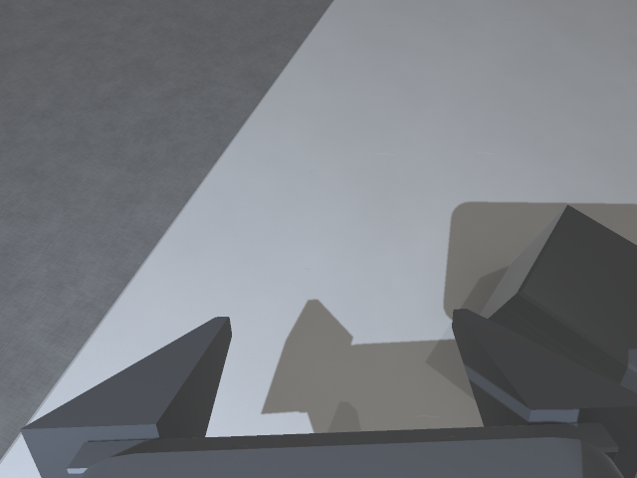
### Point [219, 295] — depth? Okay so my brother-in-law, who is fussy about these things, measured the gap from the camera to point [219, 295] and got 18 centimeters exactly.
The camera is 18 centimeters from point [219, 295].

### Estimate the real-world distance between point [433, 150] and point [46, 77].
I get 125.4 centimeters.

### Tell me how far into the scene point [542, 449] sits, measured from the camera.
The camera is 5.9 centimeters from point [542, 449].

